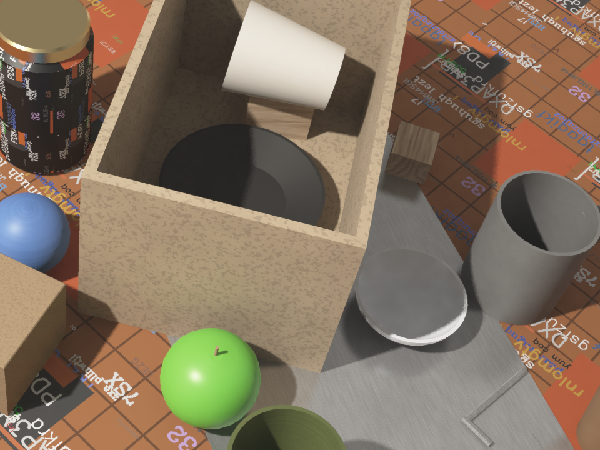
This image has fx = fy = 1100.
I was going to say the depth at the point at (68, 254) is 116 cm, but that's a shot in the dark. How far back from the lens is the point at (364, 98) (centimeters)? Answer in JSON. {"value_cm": 104.7}
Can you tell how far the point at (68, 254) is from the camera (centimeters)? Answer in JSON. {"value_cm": 91.2}
